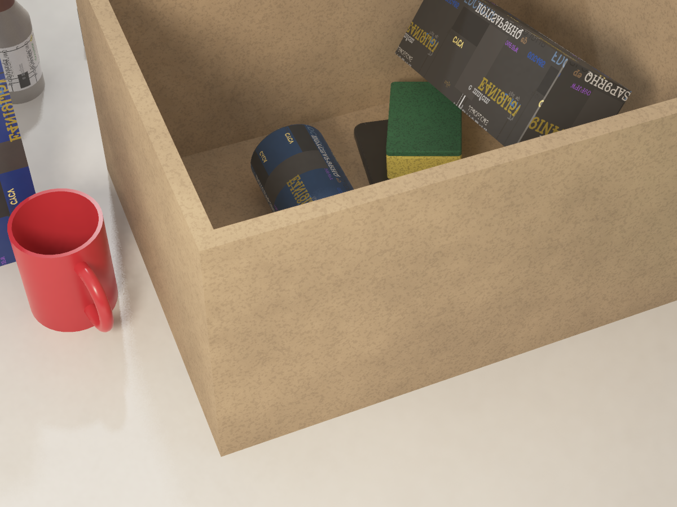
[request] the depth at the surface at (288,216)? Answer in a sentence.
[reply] The camera sees the surface at (288,216) at a depth of 617 millimetres.
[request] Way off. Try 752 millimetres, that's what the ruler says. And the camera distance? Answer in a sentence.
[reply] The distance from the camera to the surface at (288,216) is 752 millimetres.
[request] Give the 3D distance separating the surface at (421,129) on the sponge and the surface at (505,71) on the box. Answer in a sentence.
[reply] A string stretched from the surface at (421,129) on the sponge to the surface at (505,71) on the box would measure 162 millimetres.
